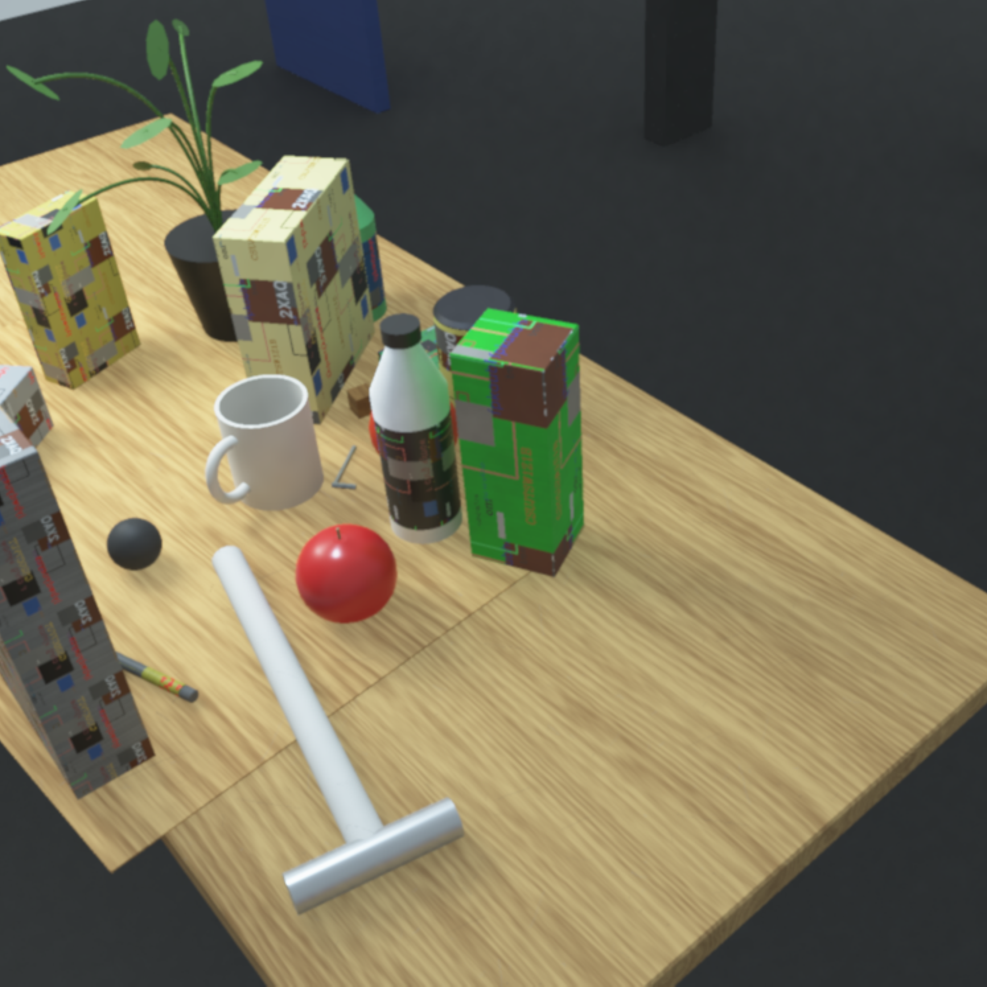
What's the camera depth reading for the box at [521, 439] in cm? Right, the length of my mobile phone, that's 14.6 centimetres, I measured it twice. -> 87.4
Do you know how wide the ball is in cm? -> 4.2
